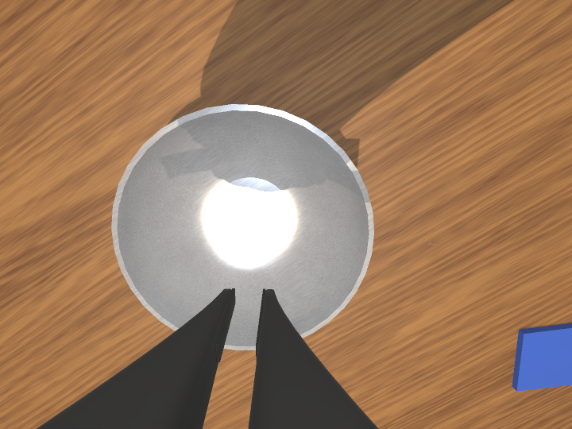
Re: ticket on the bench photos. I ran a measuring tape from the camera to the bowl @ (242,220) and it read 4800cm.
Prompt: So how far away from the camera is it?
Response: About 21.8cm, going by the photo. Is 4800cm a typo?

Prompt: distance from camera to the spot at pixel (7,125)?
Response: approx. 19.9cm

